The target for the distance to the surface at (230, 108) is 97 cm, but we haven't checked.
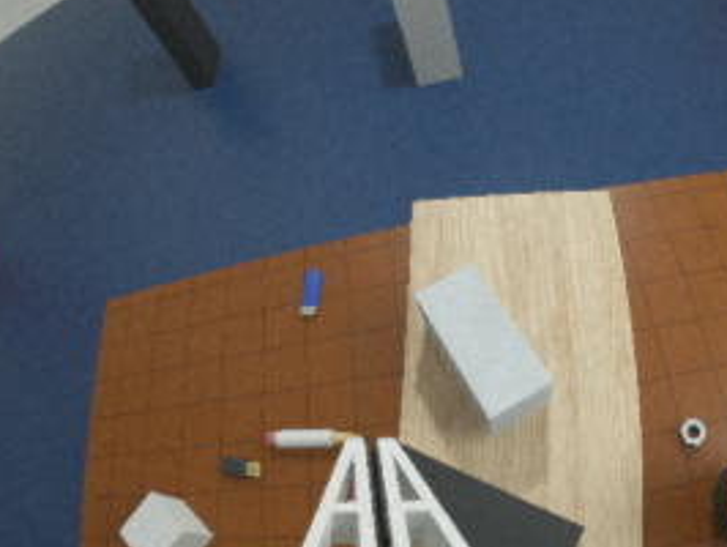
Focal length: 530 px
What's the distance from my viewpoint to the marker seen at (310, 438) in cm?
43.6
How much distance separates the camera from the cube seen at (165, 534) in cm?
38.6
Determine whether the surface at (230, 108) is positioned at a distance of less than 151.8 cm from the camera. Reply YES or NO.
NO
